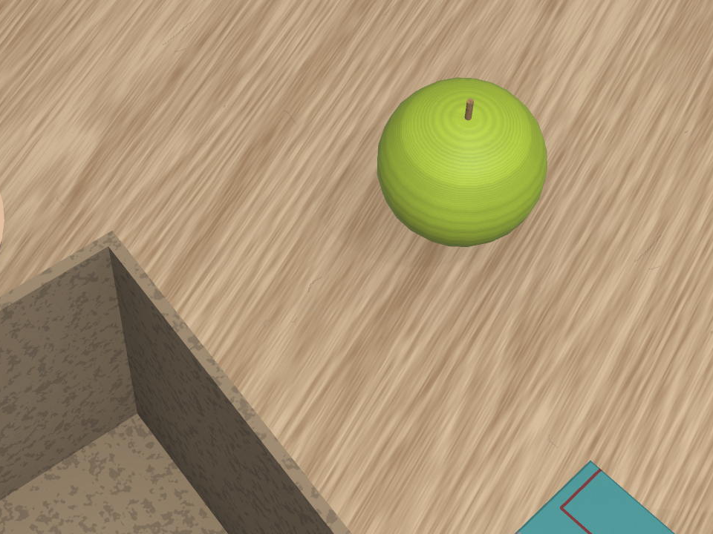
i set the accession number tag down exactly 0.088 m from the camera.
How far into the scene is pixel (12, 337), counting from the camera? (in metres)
Its depth is about 0.557 m.
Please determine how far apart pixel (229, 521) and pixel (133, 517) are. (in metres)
~0.038 m
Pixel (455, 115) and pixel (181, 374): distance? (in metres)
roughly 0.157 m
